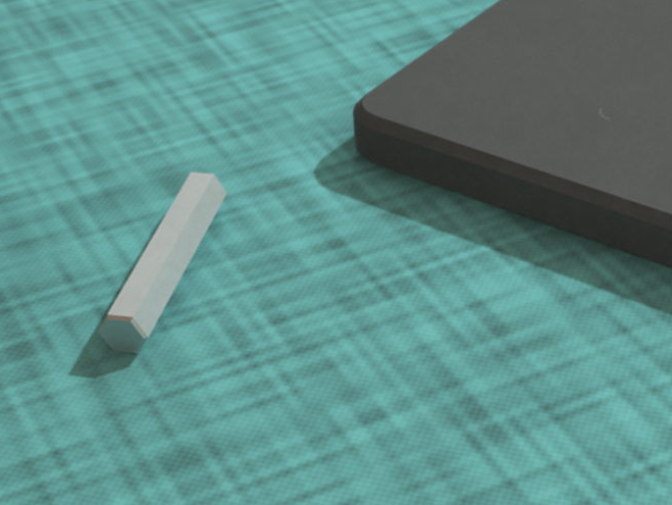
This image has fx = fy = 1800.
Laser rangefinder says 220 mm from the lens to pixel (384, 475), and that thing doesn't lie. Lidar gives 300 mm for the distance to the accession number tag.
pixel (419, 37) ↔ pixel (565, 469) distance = 116 mm.
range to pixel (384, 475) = 220 mm.
